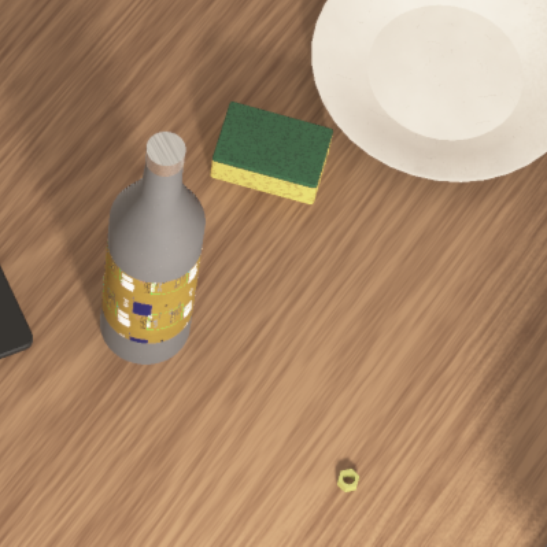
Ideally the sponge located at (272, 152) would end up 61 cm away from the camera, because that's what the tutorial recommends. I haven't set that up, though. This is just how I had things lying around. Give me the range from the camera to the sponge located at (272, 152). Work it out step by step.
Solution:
Physical span ≈ 9.3 cm
Edge pixels: (219, 138), (323, 167)
Span in the image = √((323 − 219)² + (167 − 138)²) = 108 px
Focal length ≈ 3260 px
Depth = focal length × physical span / span in the image = 3260 × 9.3 / 108 = 280.7 cm
